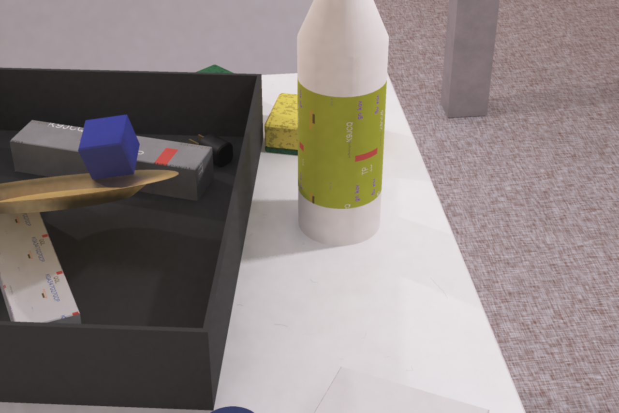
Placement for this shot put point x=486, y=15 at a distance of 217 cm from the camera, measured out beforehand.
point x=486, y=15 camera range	217 cm.
